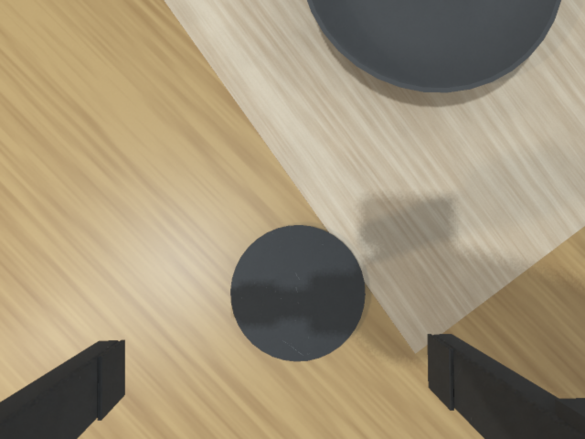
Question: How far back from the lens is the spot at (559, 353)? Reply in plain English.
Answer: I'd estimate 25 centimetres.

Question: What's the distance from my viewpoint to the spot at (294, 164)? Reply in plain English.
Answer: The camera is 25.1 centimetres from the spot at (294, 164).

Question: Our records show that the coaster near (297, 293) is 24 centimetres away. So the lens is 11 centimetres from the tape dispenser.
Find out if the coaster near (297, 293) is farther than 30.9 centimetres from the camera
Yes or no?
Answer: No

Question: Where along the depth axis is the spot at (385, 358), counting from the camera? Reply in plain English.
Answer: The depth is 24.4 centimetres.

